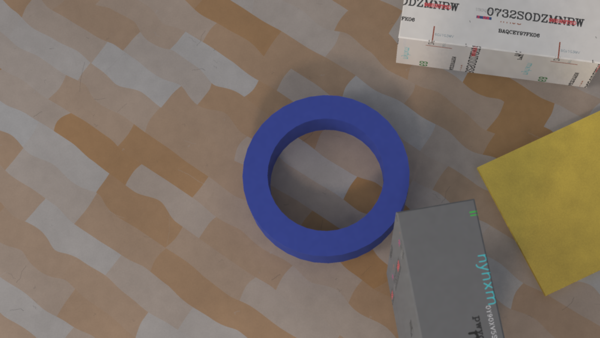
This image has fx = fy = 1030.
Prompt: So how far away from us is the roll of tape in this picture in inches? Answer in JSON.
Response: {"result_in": 26.9}

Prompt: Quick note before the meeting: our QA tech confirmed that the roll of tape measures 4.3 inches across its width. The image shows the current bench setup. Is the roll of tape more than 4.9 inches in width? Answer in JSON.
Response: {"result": false}

